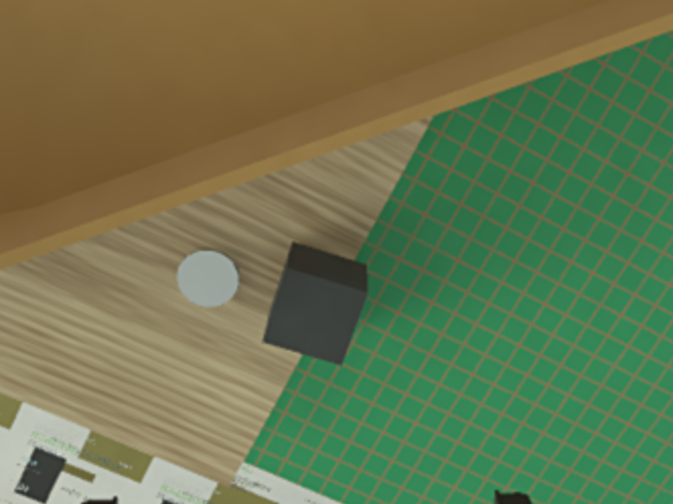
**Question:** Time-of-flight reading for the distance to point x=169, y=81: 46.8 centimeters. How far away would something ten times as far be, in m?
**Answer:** 4.68

